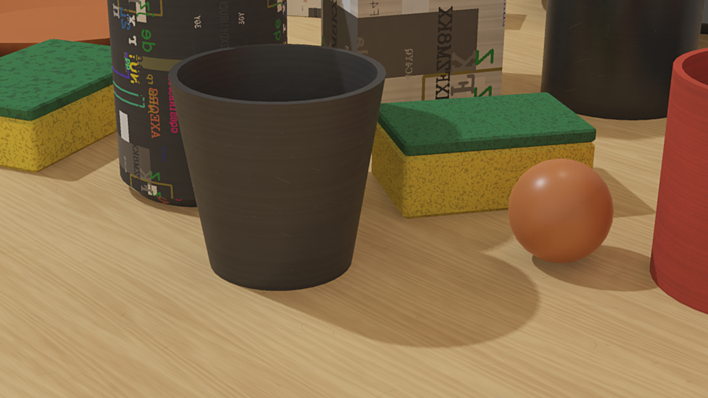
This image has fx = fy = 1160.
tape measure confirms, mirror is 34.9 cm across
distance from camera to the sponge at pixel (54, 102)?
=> approx. 53.1 cm
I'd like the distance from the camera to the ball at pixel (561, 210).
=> approx. 42.3 cm
